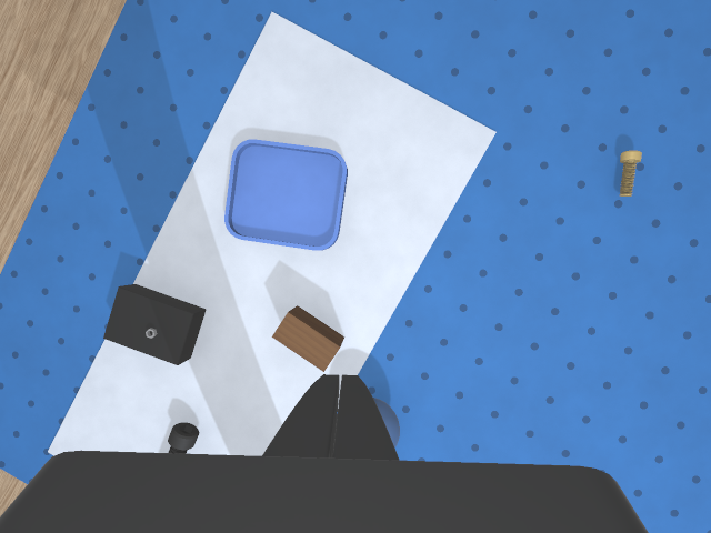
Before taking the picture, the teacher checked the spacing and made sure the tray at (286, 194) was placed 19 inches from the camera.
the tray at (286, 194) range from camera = 19 inches
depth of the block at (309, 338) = 17.4 inches
